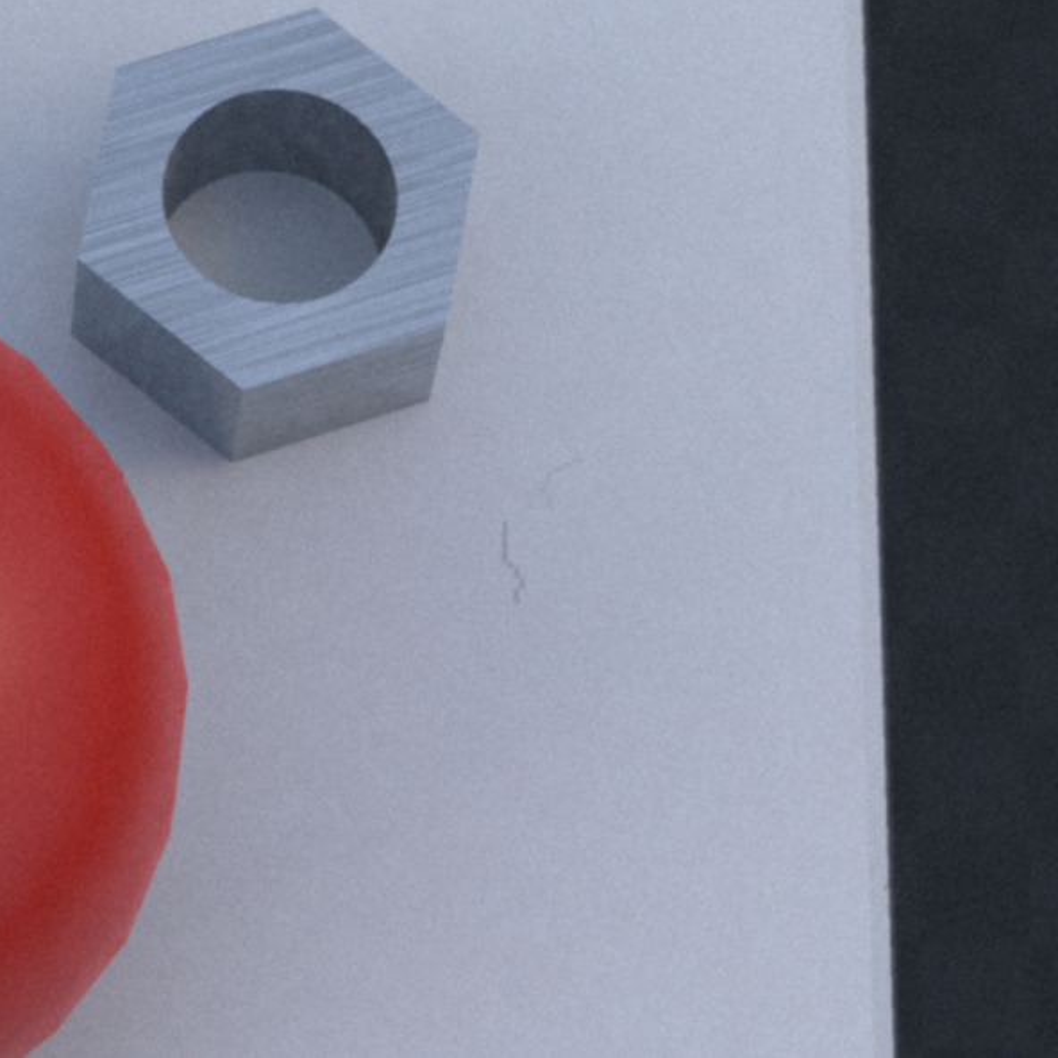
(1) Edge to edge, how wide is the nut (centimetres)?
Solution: 3.2 cm
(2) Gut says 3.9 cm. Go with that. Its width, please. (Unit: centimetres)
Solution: 3.2 cm
